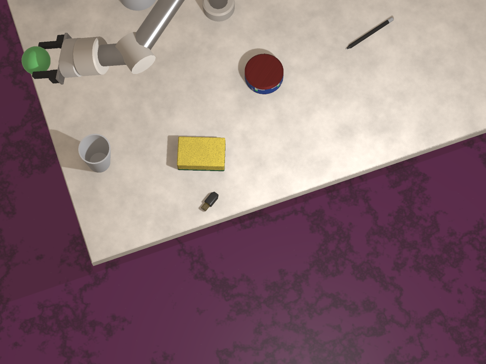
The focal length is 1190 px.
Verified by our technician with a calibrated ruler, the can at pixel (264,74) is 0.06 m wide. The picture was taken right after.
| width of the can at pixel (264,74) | 0.06 m |
